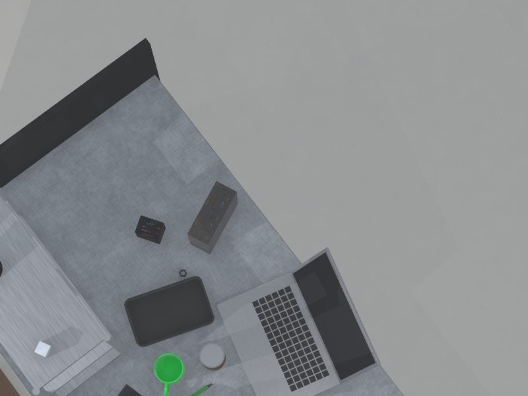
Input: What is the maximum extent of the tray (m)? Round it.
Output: 0.2 m.
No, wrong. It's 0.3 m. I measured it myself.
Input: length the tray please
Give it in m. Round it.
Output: 0.3 m.
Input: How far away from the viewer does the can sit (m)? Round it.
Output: 5.7 m.
